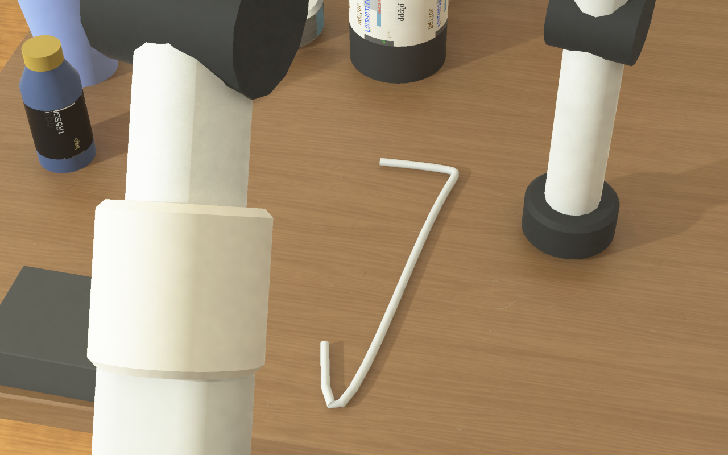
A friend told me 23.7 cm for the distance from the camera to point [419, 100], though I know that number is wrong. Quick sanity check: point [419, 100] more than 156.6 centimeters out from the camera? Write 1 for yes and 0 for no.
0
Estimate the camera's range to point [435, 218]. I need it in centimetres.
92.1
